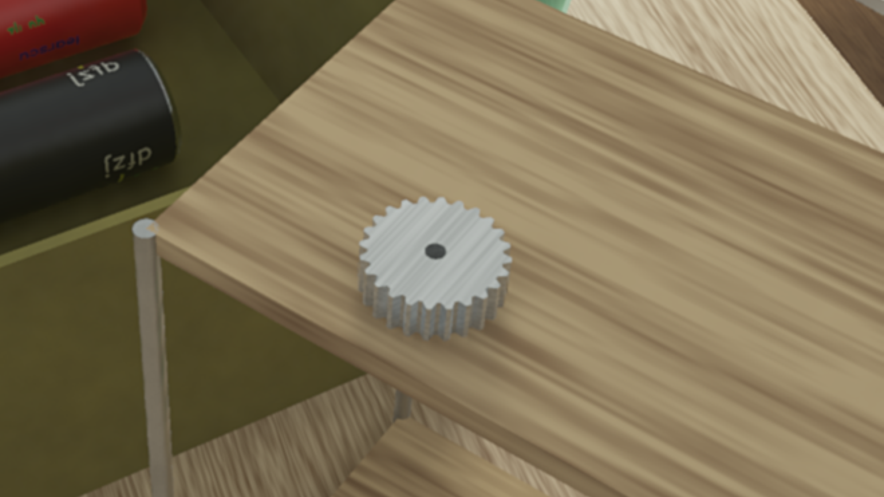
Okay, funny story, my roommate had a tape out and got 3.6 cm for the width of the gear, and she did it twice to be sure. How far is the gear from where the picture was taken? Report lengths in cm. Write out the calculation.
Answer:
Physical span = 3.6 cm (from the question)
Edge pixels: (358, 268), (509, 268)
Apparent span = 509 - 358 = 151 px
Focal length ≈ 1780 px
Depth = focal length × physical span / apparent span = 1780 × 3.6 / 151 = 42.4 cm
